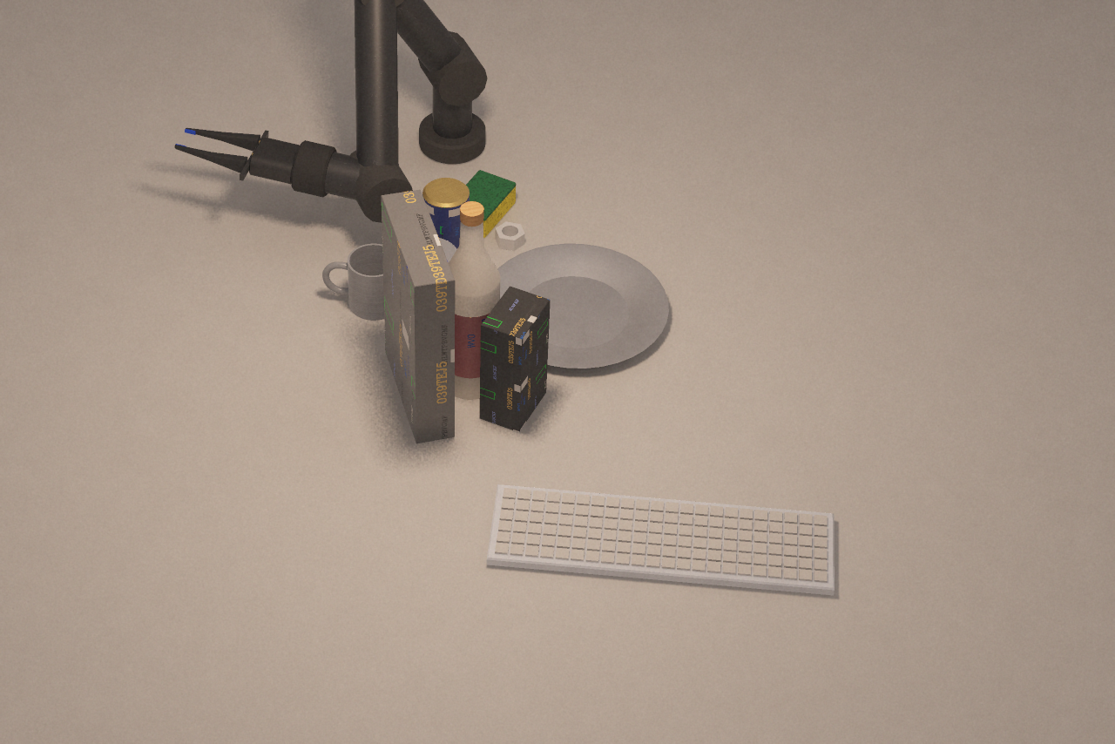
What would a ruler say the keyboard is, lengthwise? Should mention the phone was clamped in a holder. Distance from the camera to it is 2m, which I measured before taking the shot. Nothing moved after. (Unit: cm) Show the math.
Depth = 200.0 cm, as given
Edge pixels: (491, 524), (834, 554)
Span in pixels = √((834 - 491)² + (554 - 524)²) = 344 px
Focal length ≈ 2180 px
Real span = depth · span in pixels / focal length = 200.0 · 344 / 2180 = 31.6 cm
